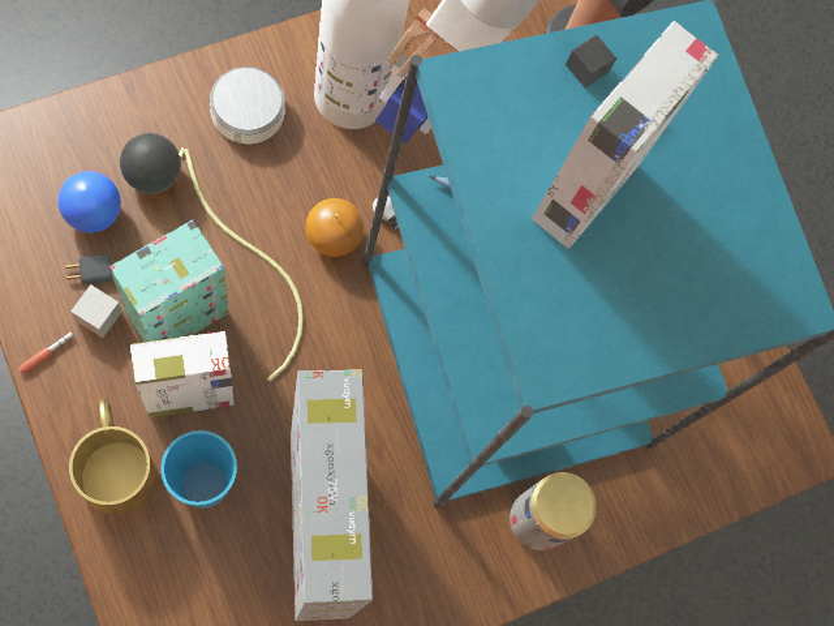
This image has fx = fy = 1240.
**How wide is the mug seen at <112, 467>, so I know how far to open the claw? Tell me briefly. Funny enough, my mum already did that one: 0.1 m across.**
0.1 m wide.

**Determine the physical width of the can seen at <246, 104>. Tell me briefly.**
0.1 m wide.

